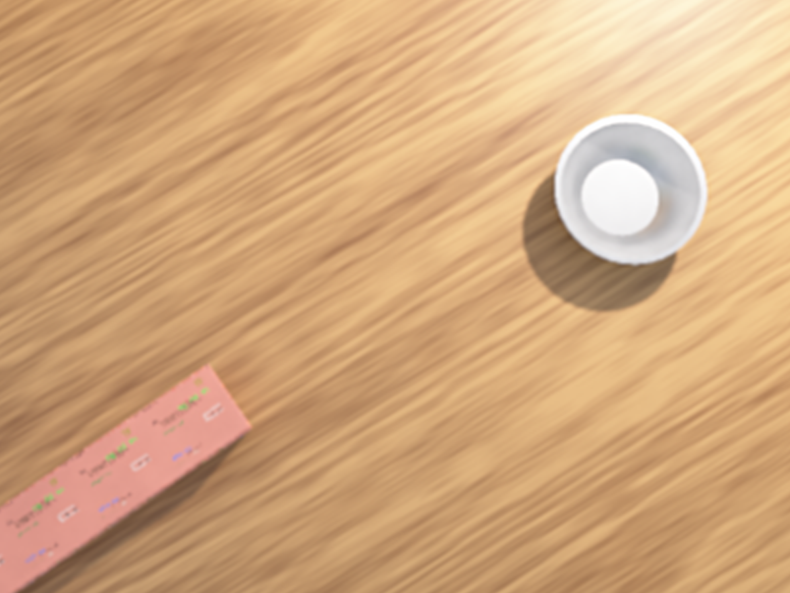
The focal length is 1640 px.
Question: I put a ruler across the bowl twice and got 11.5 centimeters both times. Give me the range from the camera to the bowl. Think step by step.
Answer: True span: about 11.5 cm (given)
Endpoints: (556, 189), (705, 189)
Span in the image = 705 - 556 = 149 px
Distance = focal length * true span / span in the image = 1640 * 11.5 / 149 = 126.6 cm
